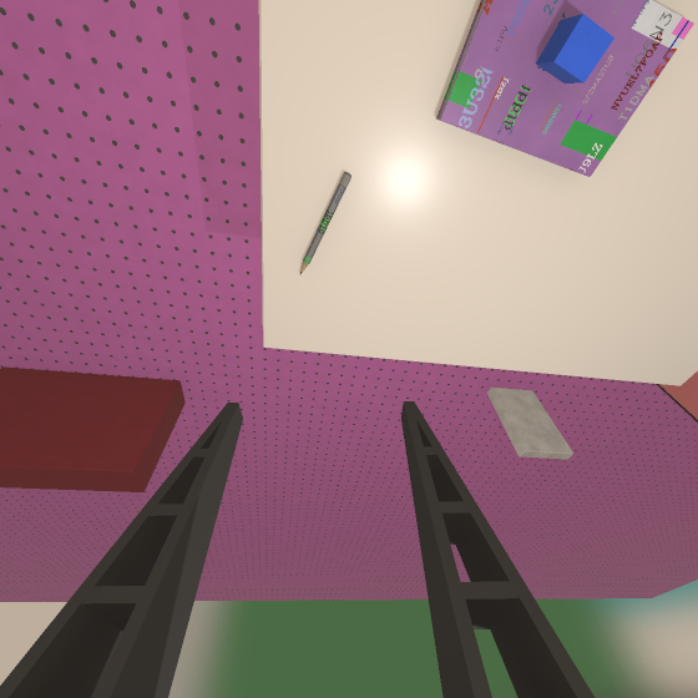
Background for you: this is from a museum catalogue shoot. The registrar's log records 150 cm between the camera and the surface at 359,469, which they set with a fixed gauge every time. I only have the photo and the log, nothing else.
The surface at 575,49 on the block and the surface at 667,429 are 181 cm apart.
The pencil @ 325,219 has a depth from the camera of 27 cm.
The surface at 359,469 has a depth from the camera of 150 cm.
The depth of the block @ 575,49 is 19 cm.
